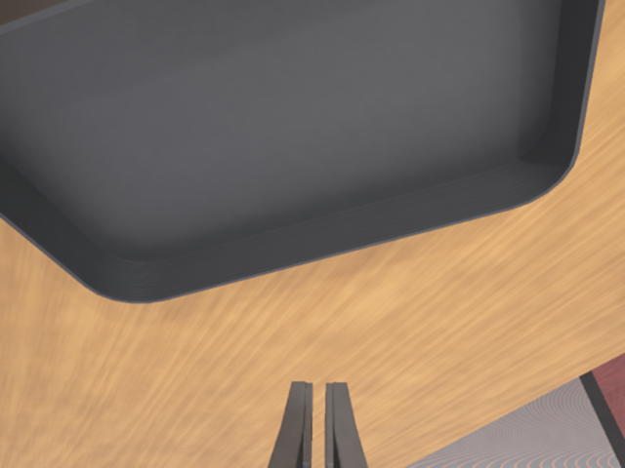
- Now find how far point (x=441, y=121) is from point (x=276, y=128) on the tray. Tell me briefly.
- About 82 millimetres, straight-line.
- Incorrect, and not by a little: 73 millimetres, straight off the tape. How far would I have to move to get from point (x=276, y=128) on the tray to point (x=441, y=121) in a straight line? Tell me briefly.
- It comes to 73 millimetres.
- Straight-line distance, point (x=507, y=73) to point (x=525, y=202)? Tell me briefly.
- It comes to 60 millimetres.
